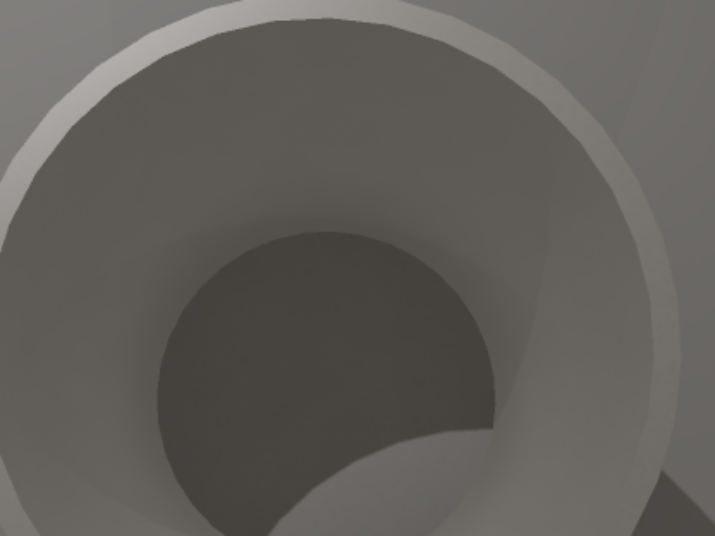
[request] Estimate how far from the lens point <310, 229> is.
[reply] 38.5 cm
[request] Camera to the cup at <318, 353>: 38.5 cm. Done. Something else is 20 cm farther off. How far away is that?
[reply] 58.5 cm
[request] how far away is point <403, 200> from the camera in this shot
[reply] 36.1 cm
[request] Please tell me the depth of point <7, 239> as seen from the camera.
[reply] 29 cm
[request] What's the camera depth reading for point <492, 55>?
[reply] 29.1 cm
